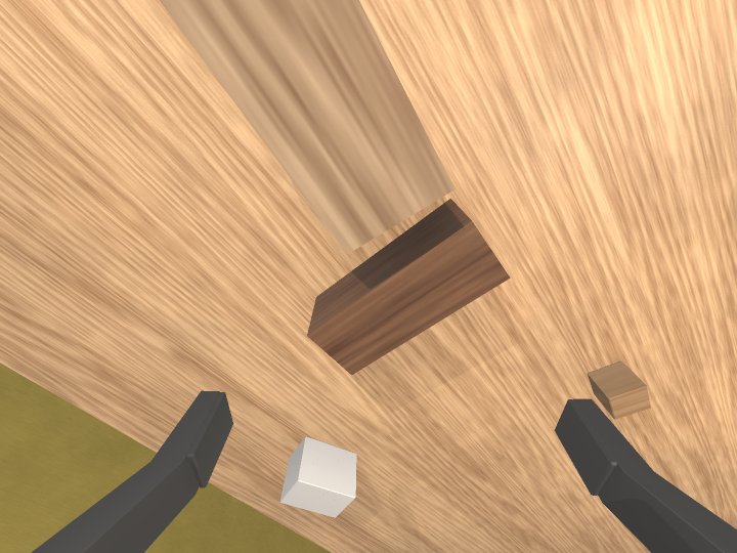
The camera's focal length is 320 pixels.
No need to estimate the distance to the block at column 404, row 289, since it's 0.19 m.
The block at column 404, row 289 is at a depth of 0.19 m.
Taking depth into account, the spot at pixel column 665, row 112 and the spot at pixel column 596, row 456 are 0.2 m apart.
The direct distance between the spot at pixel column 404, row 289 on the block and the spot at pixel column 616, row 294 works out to 0.18 m.
